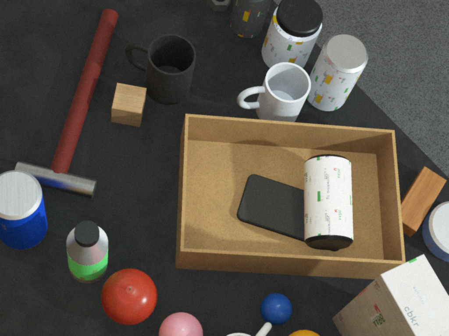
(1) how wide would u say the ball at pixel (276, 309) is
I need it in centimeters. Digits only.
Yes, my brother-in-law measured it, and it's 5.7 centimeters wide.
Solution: 5.7
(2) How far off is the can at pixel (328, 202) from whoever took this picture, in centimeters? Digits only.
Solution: 149
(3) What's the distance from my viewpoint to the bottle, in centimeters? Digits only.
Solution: 134.2
